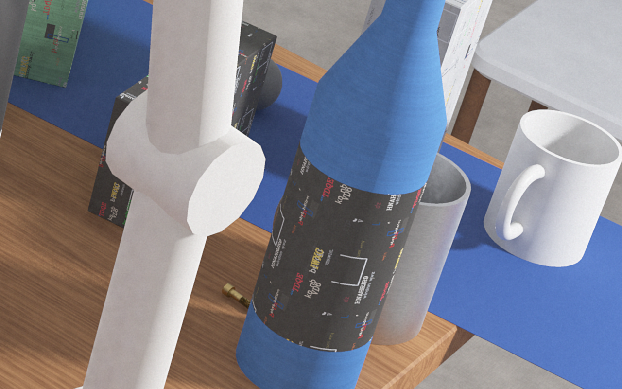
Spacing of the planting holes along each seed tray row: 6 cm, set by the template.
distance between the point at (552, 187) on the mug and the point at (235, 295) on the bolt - 25 cm
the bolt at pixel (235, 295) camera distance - 120 cm
